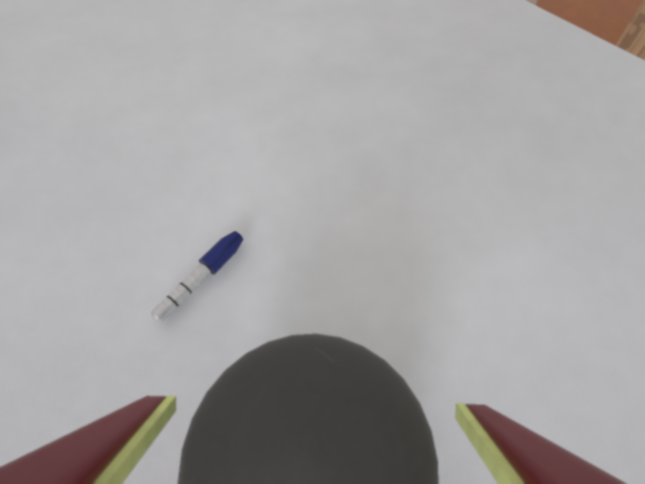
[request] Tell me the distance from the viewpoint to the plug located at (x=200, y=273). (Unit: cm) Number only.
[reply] 16.7
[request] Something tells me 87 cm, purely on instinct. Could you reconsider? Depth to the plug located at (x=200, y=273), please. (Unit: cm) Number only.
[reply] 16.7
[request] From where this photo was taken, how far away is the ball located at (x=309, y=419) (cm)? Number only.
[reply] 7.9
